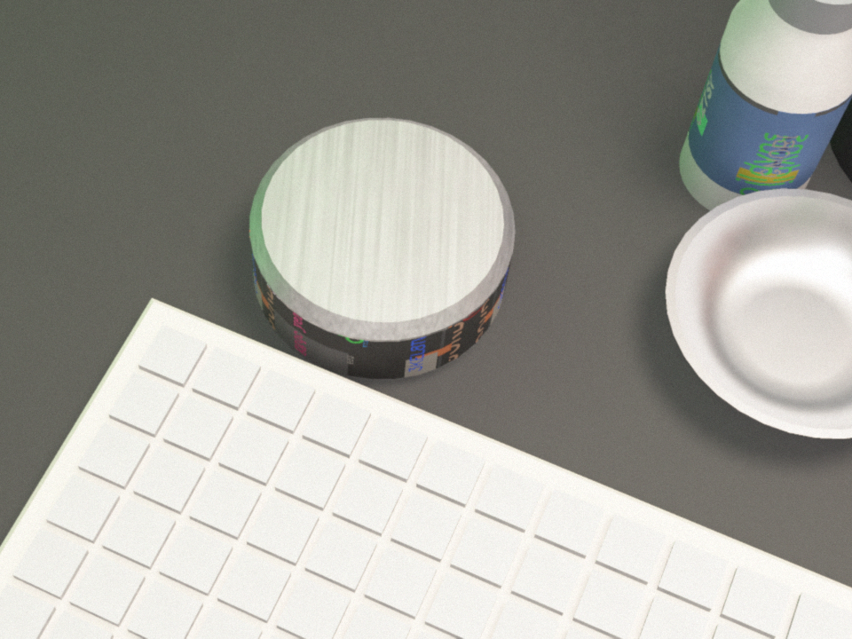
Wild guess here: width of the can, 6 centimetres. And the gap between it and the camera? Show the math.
True span ≈ 8.2 cm
Endpoints: (250, 249), (512, 249)
Span in the image = 512 - 250 = 262 px
Focal length ≈ 1440 px
Depth = focal length × true span / span in the image = 1440 × 8.2 / 262 = 45.1 cm
